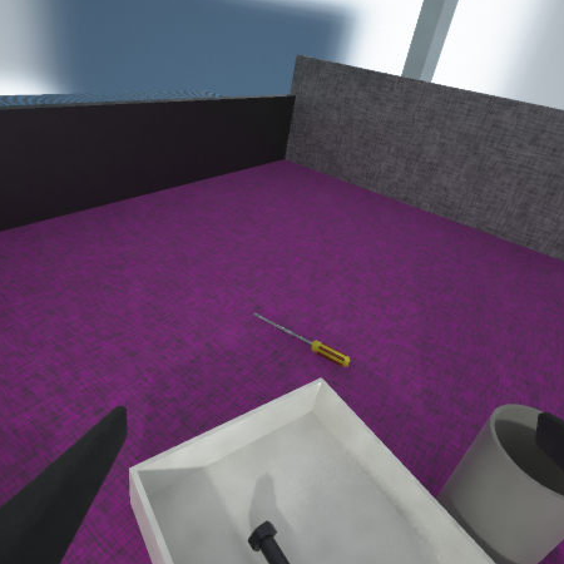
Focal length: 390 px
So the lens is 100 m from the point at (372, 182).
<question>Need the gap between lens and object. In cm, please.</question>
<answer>It looks closer to 100 cm, so I'd double-check that 100 m.</answer>
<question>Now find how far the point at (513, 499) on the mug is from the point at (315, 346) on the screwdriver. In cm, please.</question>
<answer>24 cm</answer>
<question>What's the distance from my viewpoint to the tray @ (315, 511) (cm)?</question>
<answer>32 cm</answer>
